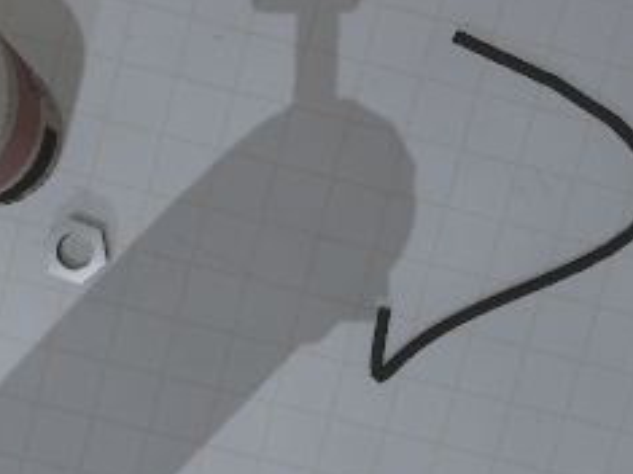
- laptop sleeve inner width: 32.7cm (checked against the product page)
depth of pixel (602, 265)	39.1cm
